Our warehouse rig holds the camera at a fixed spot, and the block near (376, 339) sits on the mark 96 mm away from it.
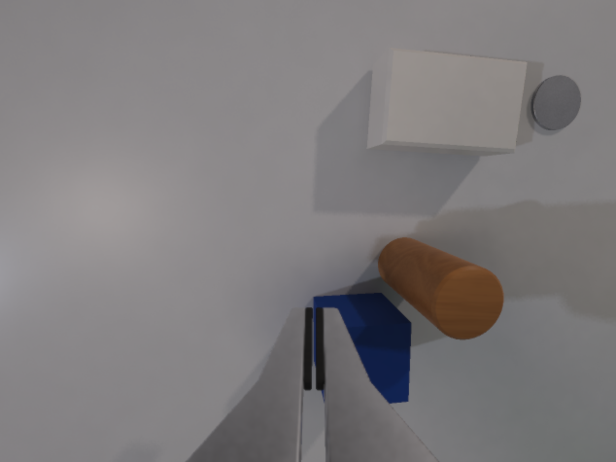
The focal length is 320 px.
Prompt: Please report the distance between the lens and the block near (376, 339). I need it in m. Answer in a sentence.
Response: It's 0.096 m, as stated.

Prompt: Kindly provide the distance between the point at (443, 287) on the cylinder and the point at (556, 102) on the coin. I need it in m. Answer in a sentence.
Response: It comes to 0.093 m.

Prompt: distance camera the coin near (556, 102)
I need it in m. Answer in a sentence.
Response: That's 0.117 m.

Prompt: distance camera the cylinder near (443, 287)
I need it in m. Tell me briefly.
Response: 0.079 m from the camera.

